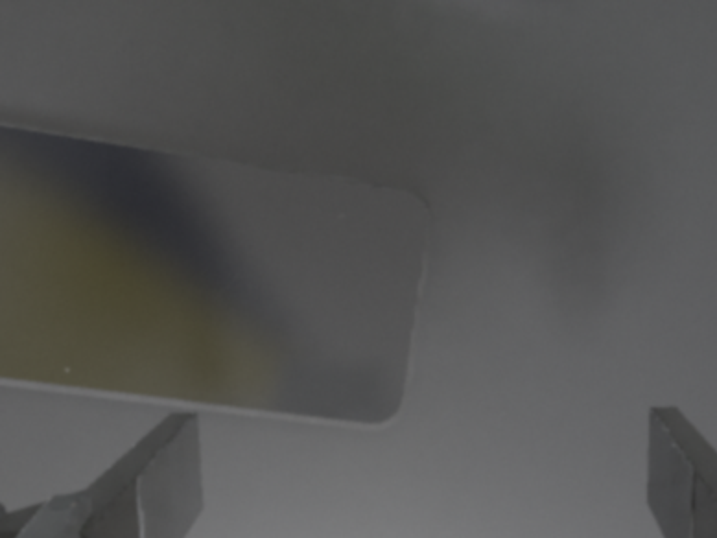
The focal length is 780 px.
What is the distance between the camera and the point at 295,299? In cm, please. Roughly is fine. The camera sees the point at 295,299 at a depth of 22 cm.
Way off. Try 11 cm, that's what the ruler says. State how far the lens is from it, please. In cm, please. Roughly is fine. The camera depth at the point at 295,299 is 11 cm.
